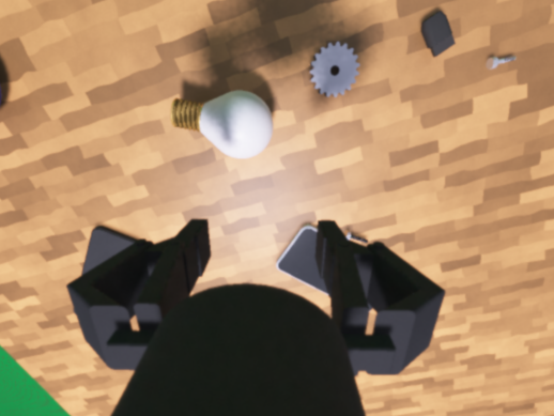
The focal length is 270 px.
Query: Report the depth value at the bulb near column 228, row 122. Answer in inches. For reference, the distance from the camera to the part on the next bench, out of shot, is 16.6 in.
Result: ~8.5 in
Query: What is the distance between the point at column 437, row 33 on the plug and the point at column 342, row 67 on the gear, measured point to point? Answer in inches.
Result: ~3.3 in
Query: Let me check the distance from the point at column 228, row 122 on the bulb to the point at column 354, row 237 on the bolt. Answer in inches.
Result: ~7.7 in
